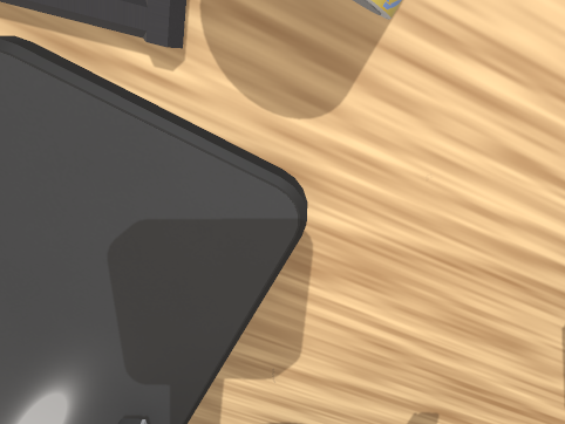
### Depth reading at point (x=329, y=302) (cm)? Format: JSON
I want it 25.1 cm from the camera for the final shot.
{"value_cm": 11.1}

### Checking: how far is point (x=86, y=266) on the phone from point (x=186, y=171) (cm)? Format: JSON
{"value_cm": 3.7}

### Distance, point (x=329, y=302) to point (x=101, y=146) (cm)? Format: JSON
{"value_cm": 6.7}

